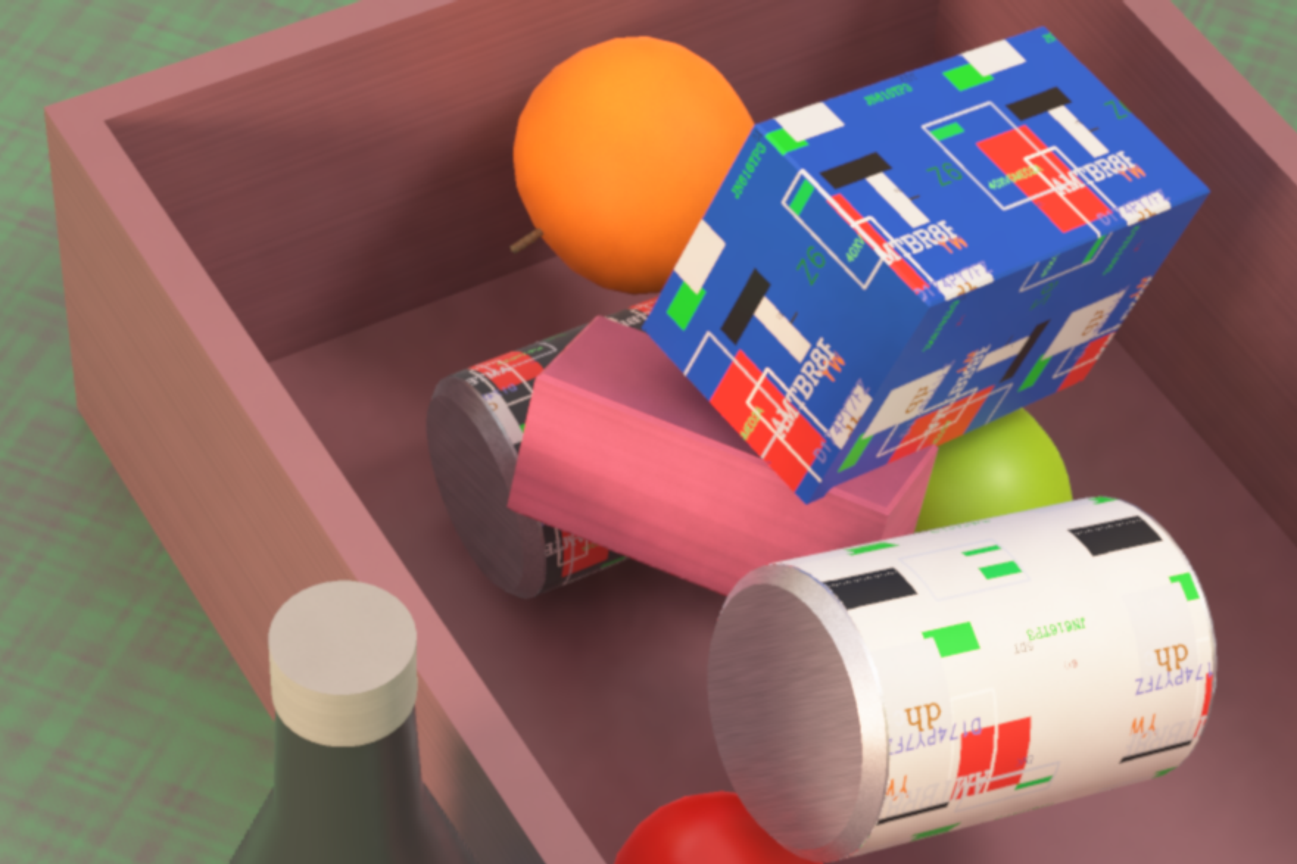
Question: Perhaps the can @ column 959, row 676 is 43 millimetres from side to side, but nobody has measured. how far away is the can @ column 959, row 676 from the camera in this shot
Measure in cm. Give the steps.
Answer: Physical span ≈ 7.2 cm
Opposite edges: (925, 532), (999, 817)
Apparent span = √((999 − 925)² + (817 − 532)²) = 294 px
Focal length ≈ 3830 px
Depth = focal length × physical span ÷ apparent span = 3830 × 7.2 ÷ 294 = 93.8 cm
